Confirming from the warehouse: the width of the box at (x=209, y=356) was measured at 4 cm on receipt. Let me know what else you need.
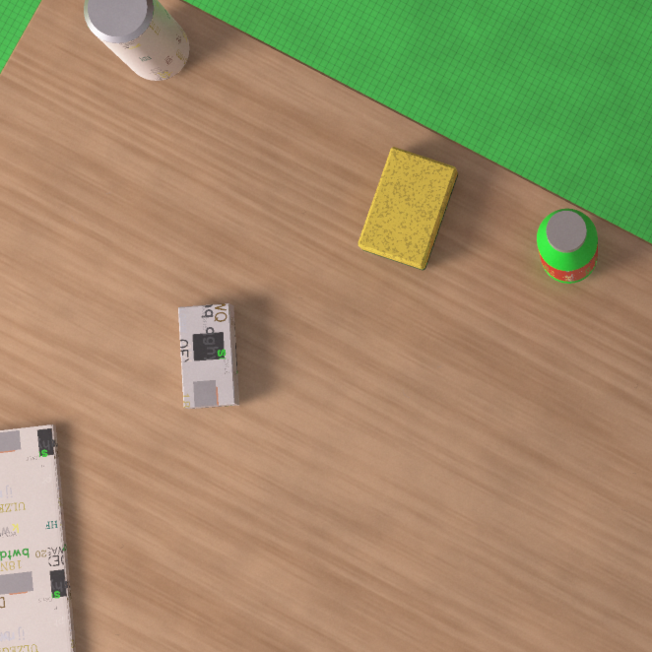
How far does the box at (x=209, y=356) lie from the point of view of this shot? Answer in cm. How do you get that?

Physical size = 4.0 cm (from the question)
Edge pixels: (181, 357), (236, 354)
Apparent size = sqrt((236 - 181)**2 + (357 - 354)**2) = 55 px
Focal length ~ 1880 px
Distance from the camera = focal length * physical size / apparent size = 1880 * 4.0 / 55 = 136.7 cm
